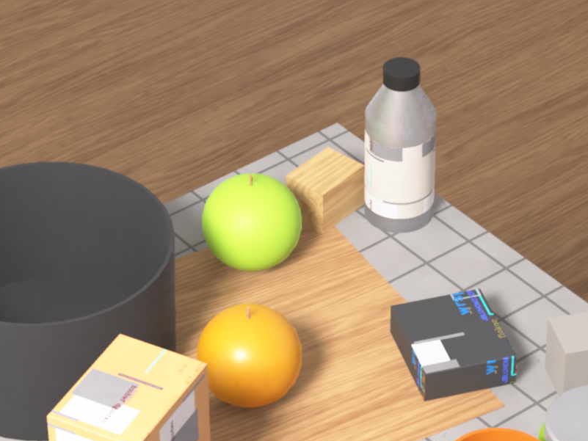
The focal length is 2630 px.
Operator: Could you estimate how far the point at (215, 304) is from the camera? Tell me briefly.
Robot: Roughly 2.1 meters from the viewpoint.
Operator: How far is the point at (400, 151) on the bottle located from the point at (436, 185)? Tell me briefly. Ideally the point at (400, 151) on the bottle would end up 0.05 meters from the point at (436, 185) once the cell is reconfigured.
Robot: I'd say 1.38 meters.
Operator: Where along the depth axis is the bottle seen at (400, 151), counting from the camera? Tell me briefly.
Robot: The depth is 2.12 meters.
